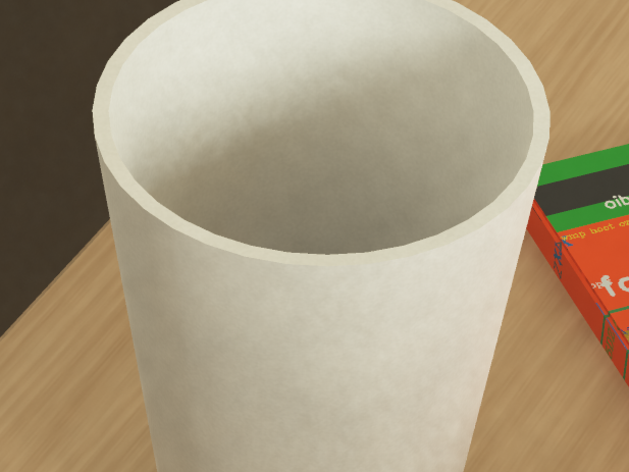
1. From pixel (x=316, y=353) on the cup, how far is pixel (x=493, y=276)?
About 36 mm.
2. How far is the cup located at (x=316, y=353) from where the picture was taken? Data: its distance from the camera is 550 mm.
550 mm.
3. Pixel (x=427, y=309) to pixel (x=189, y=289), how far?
About 43 mm.
